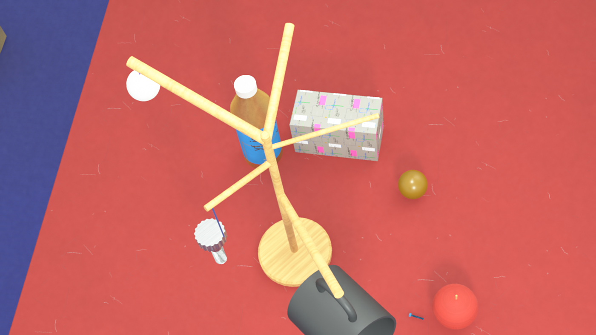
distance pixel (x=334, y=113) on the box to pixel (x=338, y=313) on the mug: 37.7 centimetres
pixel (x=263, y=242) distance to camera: 129.8 centimetres
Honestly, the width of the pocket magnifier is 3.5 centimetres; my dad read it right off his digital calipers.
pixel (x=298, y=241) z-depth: 129.3 centimetres
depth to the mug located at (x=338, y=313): 103.5 centimetres
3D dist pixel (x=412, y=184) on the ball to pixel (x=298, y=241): 18.2 centimetres
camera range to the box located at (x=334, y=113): 132 centimetres
